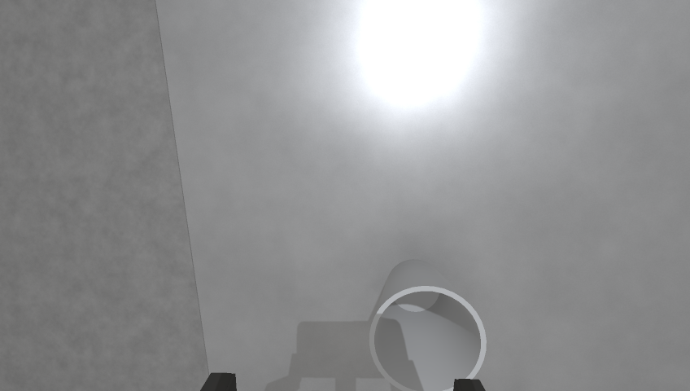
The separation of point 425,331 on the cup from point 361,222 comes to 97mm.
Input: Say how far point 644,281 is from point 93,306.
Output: around 1623mm
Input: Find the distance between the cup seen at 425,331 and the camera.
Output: around 283mm
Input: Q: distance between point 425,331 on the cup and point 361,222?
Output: 97mm
